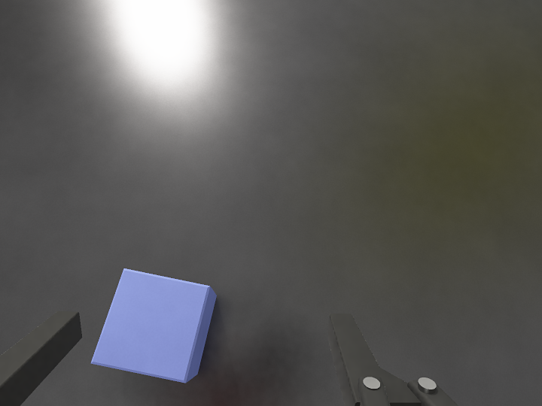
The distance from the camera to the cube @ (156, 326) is 16.9 cm.
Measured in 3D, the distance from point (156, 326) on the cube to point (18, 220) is 13.4 cm.
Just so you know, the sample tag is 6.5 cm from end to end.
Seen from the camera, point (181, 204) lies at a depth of 24 cm.
